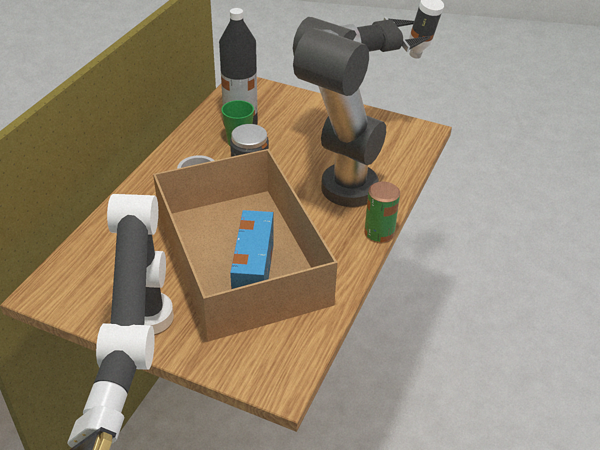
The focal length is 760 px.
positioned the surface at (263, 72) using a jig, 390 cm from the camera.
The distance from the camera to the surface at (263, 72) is 390 cm.
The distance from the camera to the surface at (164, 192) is 166 cm.
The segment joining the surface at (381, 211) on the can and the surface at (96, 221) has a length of 62.8 cm.
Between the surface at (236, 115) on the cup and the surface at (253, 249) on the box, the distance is 52.2 cm.
